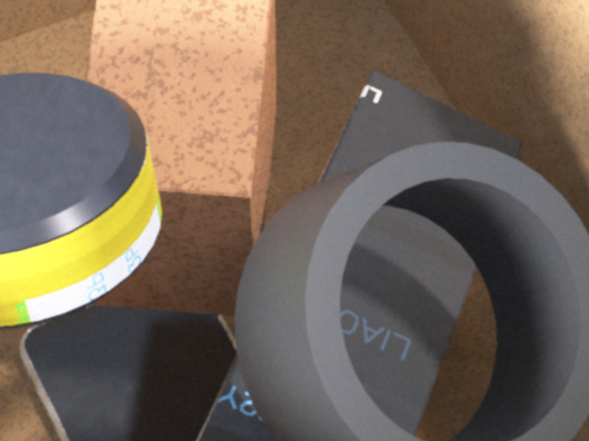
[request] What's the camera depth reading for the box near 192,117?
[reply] about 71.6 cm
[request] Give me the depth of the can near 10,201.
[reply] about 64.1 cm
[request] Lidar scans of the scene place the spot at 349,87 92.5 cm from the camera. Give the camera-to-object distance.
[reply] 92.5 cm
